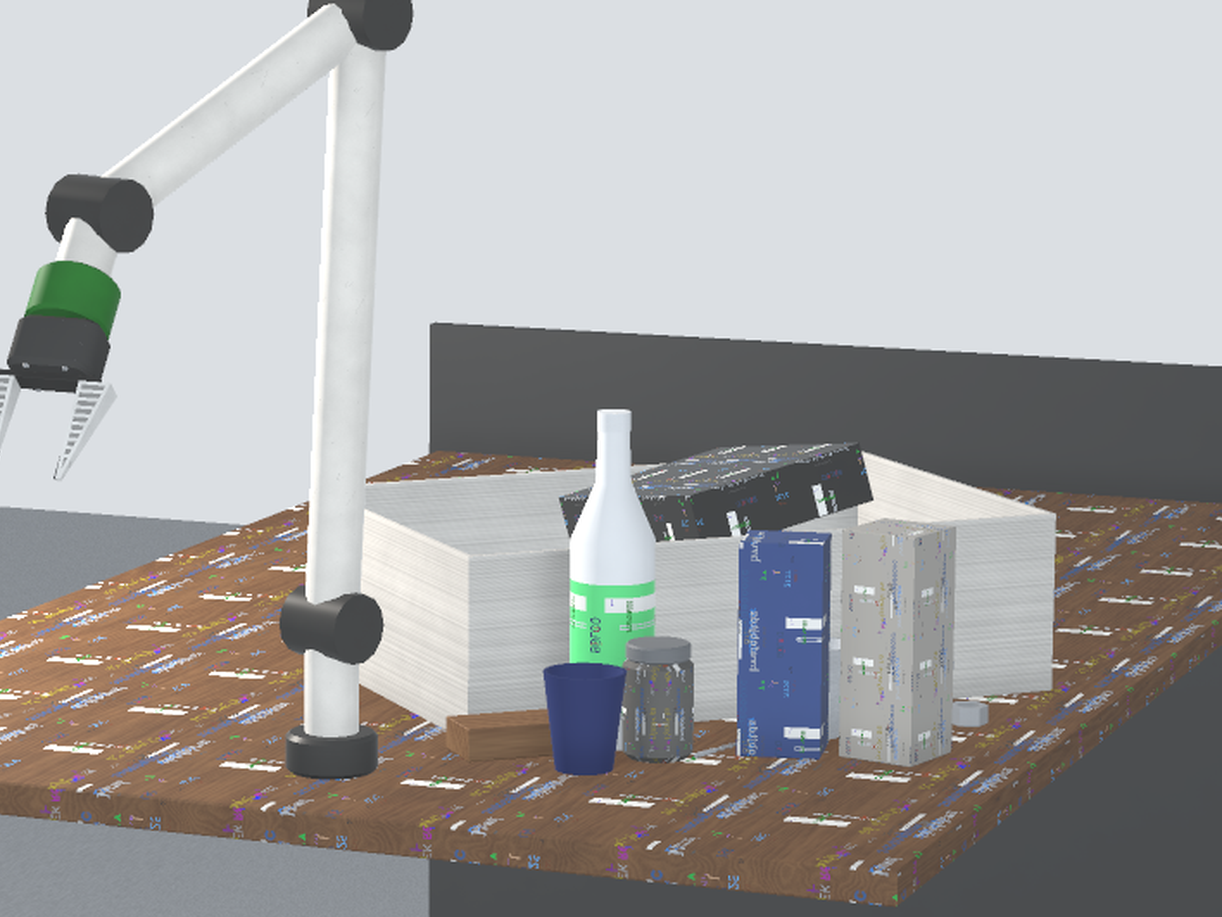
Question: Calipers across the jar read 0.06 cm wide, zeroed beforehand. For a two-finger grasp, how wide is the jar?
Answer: It looks closer to 0.06 m, so I'd double-check that 0.06 cm.

